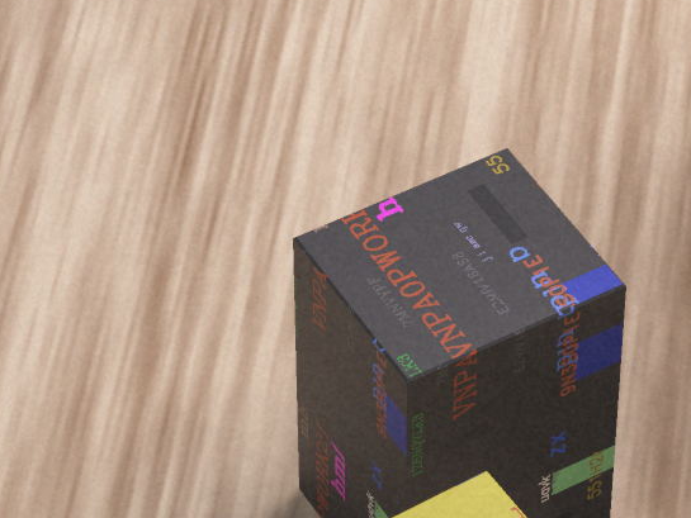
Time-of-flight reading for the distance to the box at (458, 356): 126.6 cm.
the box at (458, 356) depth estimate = 126.6 cm.
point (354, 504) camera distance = 135.5 cm.
